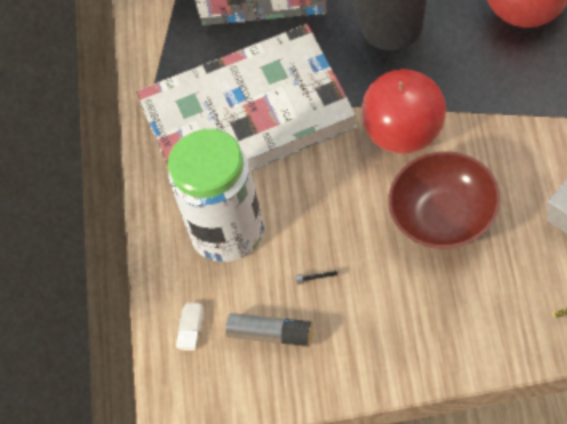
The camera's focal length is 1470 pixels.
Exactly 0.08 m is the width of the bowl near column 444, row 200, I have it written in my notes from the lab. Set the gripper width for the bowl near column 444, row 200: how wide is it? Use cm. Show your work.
Actual size = 8.0 cm (given)
There's nothing to calculate: the width is 8.0 cm.
